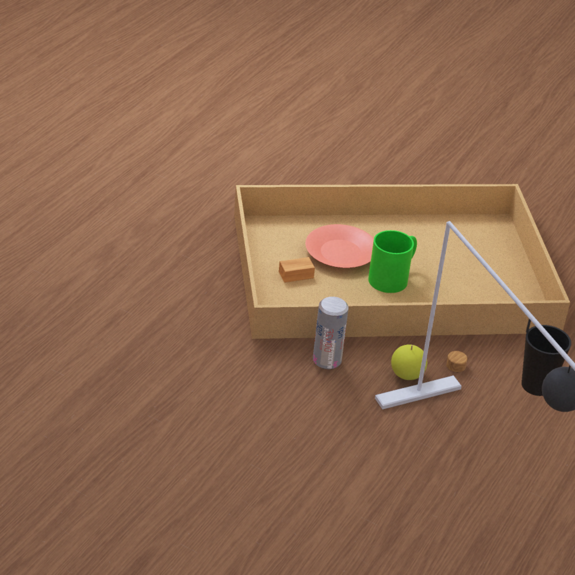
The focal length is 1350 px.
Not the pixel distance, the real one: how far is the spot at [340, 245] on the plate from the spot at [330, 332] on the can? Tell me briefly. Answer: 39 cm
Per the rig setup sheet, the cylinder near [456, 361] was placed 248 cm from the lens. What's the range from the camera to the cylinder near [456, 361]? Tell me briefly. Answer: Depth: 248 cm.
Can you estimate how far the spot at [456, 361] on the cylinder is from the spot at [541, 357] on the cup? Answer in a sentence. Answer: I get 47 cm.
